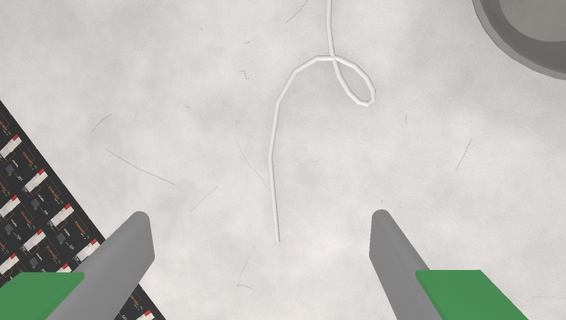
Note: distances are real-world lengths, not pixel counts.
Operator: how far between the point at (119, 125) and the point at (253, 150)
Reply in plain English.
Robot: Between the point at (119, 125) and the point at (253, 150), the distance is 0.1 m.
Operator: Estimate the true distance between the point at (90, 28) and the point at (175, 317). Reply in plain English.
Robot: A straight line from the point at (90, 28) to the point at (175, 317) would be 0.216 m long.
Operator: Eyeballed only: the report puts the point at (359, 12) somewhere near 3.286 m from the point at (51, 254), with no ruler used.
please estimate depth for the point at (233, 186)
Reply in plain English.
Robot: The range from the camera to the point at (233, 186) is 0.214 m.
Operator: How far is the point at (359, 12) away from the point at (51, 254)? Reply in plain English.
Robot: The Euclidean distance from the point at (359, 12) to the point at (51, 254) measures 1.519 m.
